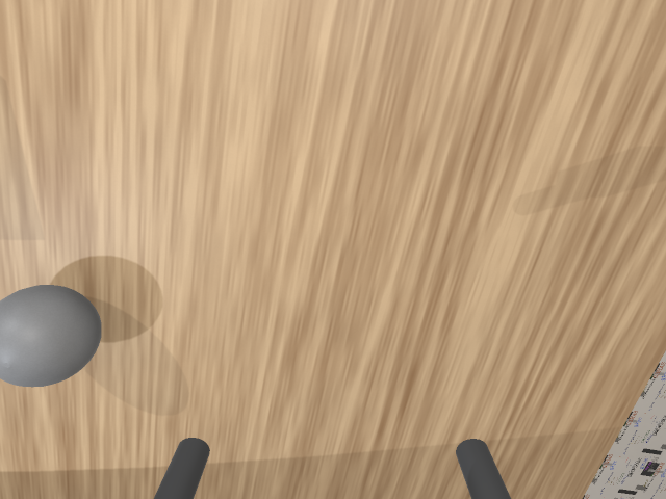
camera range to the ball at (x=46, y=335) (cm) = 20.9
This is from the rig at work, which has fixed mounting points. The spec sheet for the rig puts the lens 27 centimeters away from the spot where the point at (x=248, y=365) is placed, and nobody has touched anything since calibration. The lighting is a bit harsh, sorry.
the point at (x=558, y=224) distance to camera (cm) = 23.6
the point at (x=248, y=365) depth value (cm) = 27
